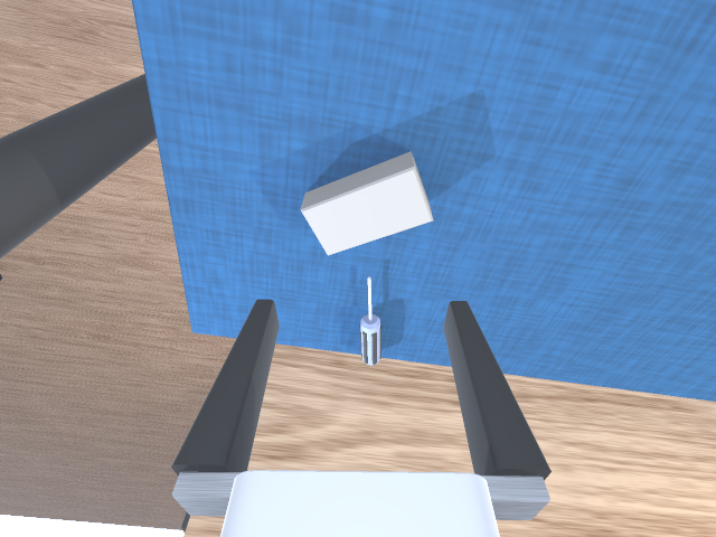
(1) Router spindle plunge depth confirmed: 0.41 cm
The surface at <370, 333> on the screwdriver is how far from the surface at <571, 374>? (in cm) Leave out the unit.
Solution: 24.2
